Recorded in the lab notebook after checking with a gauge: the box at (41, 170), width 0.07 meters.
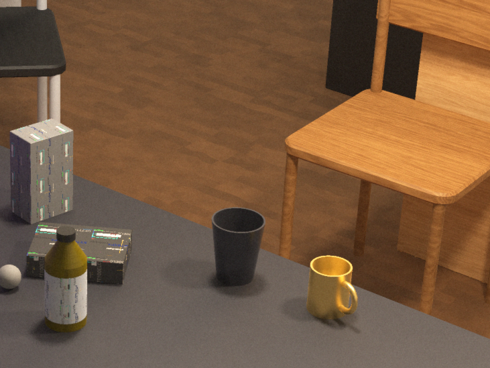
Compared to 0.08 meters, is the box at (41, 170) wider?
no
